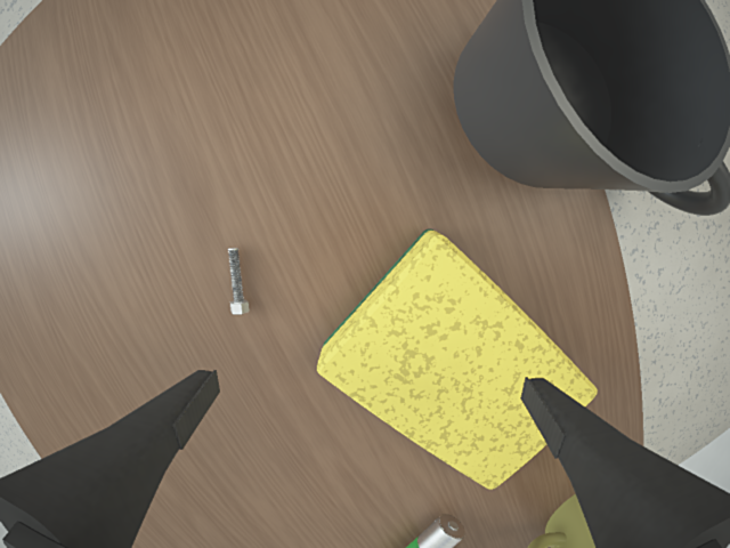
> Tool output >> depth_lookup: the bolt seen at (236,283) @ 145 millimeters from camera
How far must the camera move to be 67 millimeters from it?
78 millimeters.
